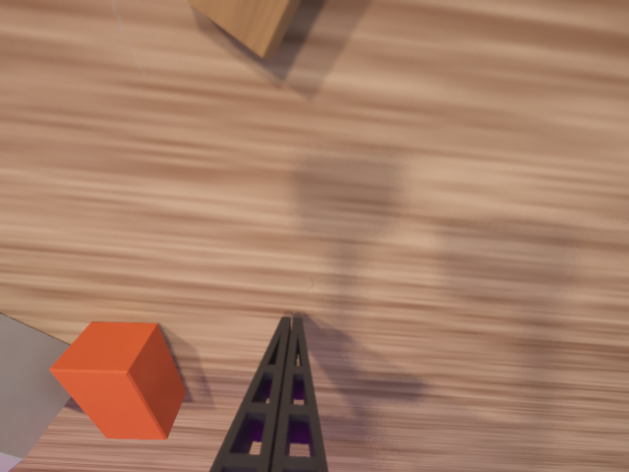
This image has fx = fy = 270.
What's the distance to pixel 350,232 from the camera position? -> 4 inches.
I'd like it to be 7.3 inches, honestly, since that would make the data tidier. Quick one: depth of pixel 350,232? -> 4 inches.
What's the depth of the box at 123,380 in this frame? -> 4.4 inches.
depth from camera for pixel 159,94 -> 3.1 inches.
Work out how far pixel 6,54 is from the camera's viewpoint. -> 2.9 inches.
